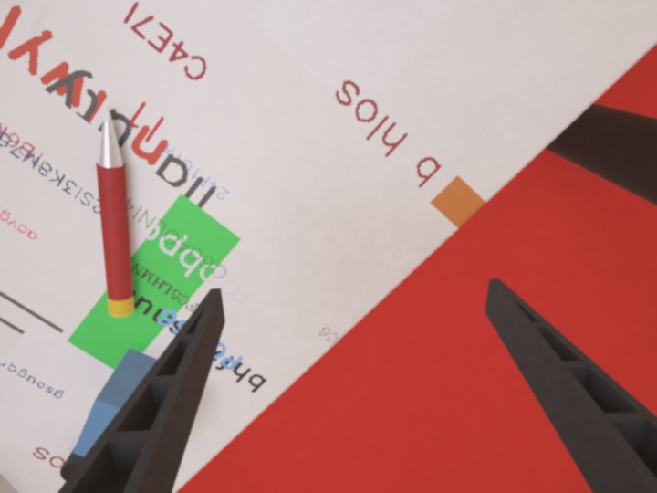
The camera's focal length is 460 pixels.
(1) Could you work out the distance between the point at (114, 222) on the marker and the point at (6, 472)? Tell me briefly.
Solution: Around 8.5 inches, point to point.
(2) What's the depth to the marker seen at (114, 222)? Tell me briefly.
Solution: 8.6 inches, roughly.
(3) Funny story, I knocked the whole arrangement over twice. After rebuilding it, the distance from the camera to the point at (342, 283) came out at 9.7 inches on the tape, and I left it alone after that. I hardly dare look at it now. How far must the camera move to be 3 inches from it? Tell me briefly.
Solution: That would be 6.7 inches.
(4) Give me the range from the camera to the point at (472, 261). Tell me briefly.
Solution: 38.3 inches.
